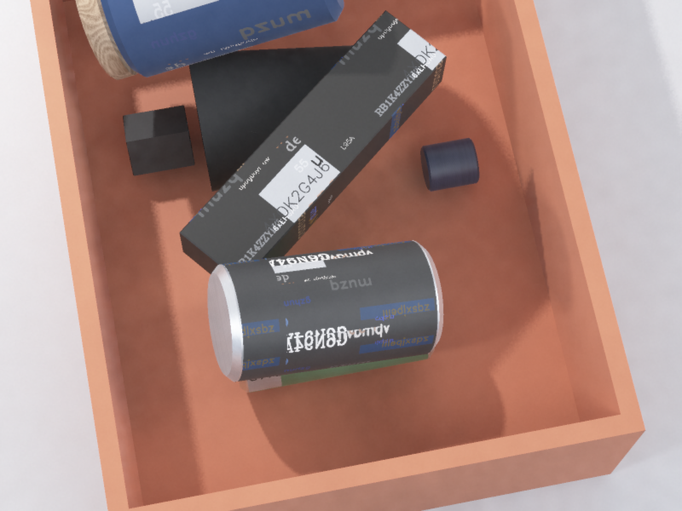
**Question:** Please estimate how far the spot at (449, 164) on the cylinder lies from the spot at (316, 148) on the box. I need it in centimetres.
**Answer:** 12.2

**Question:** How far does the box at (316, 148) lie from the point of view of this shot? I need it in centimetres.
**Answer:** 99.2

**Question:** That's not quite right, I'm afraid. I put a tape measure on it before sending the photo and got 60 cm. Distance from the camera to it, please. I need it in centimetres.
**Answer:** 60

